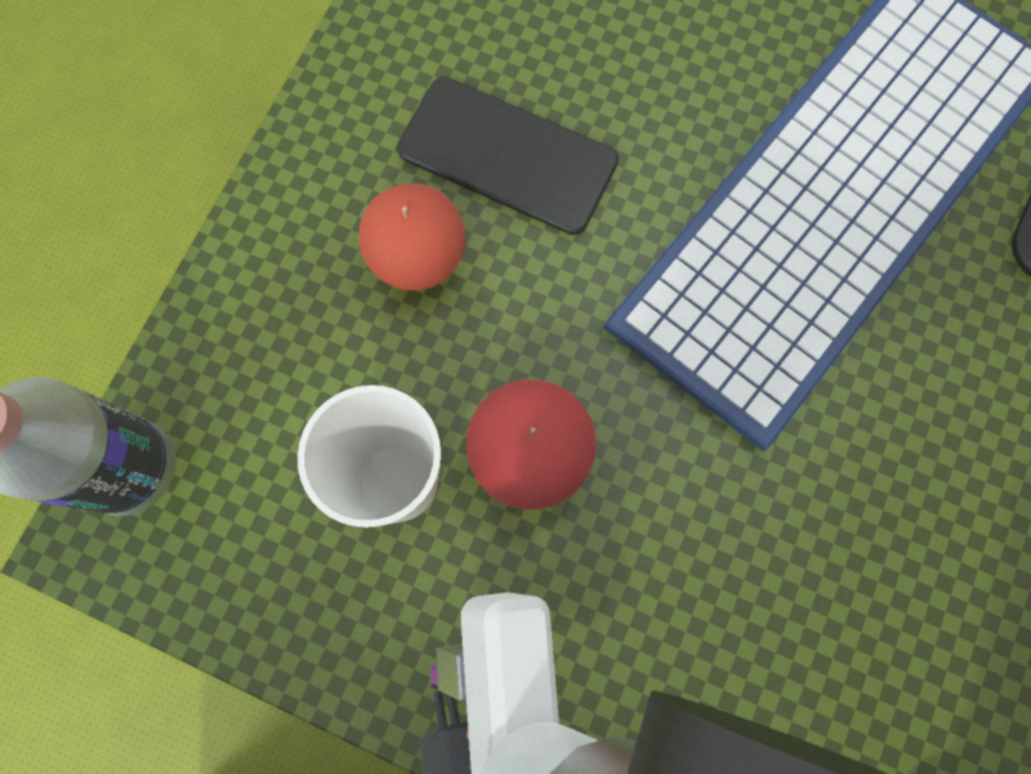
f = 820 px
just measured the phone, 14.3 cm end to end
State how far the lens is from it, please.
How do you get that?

True size = 14.3 cm (your figure)
Edge pixels: (415, 113), (601, 196)
Apparent size = √((601 − 415)² + (196 − 113)²) = 204 px
Depth = focal length × true size ÷ apparent size = 820 × 14.3 ÷ 204 = 57.5 cm
